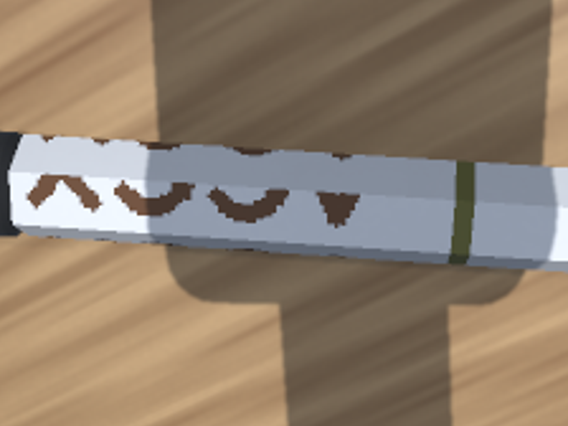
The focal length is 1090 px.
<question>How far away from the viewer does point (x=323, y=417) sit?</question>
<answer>about 111 millimetres</answer>
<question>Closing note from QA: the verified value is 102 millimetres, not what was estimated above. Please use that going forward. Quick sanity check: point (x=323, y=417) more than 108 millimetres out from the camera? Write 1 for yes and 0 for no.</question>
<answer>0</answer>
